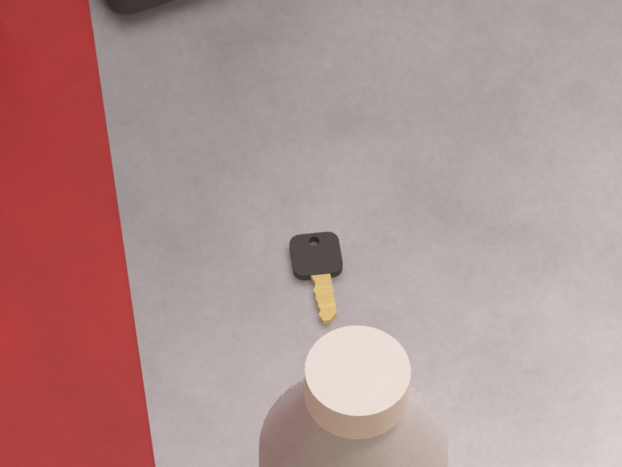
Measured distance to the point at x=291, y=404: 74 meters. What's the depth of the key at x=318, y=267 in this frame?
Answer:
About 0.86 meters.
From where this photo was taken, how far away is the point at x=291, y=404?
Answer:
I think there's been a mix-up: it looks like 0.69 meters, not 74 meters.
